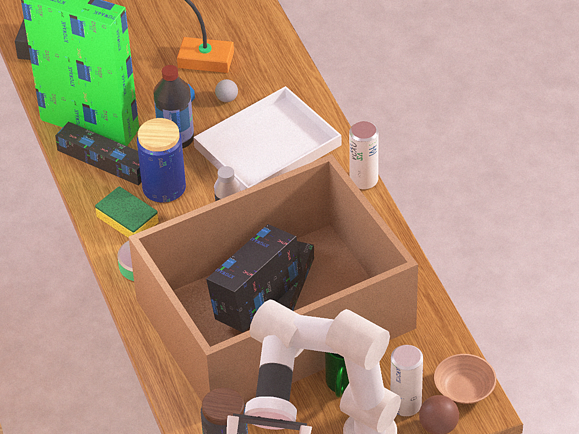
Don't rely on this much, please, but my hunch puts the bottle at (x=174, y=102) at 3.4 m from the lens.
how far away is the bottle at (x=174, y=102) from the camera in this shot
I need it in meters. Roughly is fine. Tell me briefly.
3.8 m from the camera.
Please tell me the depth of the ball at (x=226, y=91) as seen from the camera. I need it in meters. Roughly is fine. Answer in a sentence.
It's 3.9 m away.
